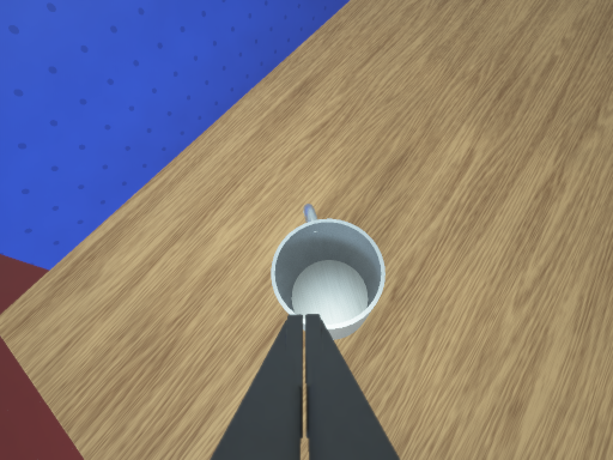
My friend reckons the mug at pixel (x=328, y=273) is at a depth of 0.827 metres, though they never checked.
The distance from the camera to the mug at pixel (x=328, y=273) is 0.307 metres.
